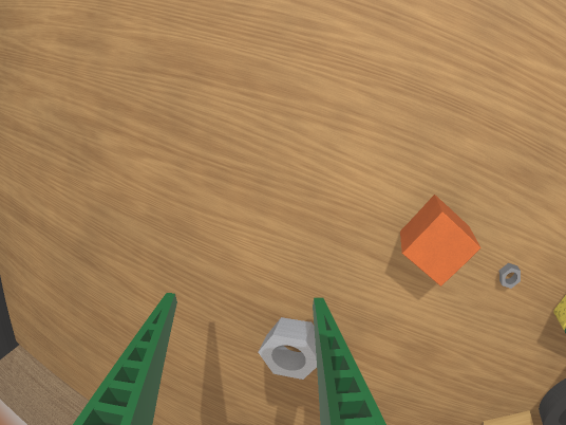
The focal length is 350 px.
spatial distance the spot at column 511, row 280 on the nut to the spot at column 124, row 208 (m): 0.275
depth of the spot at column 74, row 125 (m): 0.236
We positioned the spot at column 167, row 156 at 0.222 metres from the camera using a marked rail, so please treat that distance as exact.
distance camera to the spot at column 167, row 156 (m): 0.222
